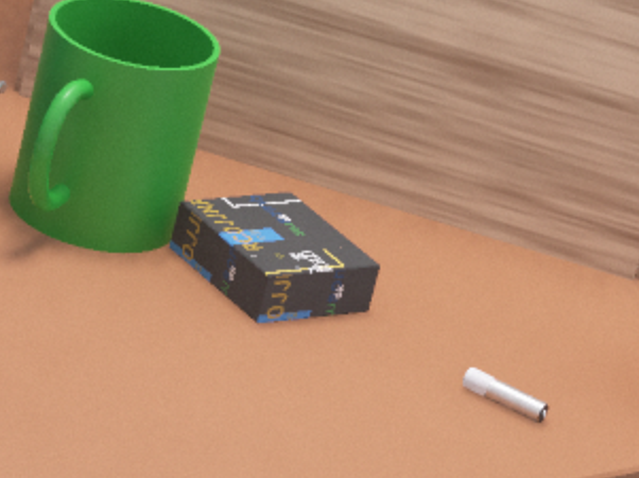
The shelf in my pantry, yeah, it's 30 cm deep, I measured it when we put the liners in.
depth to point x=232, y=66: 231 cm
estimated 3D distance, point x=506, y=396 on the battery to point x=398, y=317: 9 cm
